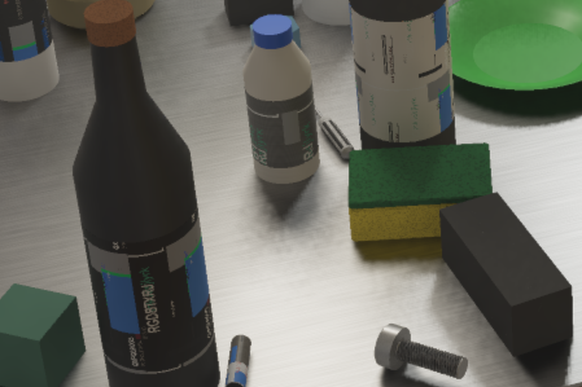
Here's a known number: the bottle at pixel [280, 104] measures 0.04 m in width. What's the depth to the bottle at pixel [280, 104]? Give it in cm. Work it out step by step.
Actual size ≈ 4.0 cm (from the question)
Edges: (246, 102), (313, 95)
Size in pixels = √((313 − 246)² + (102 − 95)²) = 67 px
Focal length ≈ 2050 px
Distance = focal length × actual size / size in pixels = 2050 × 4.0 / 67 = 122.4 cm
